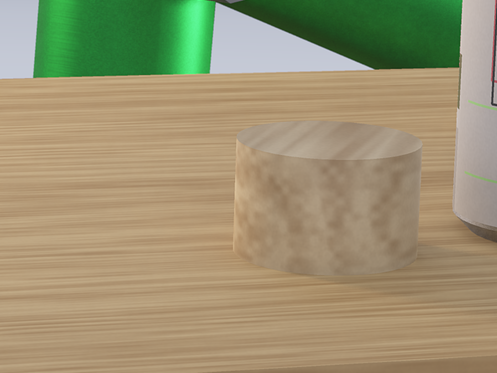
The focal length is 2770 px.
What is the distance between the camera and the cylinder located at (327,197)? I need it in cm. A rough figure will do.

around 63 centimetres

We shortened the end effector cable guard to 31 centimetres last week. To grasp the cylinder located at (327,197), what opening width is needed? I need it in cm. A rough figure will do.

around 4 centimetres

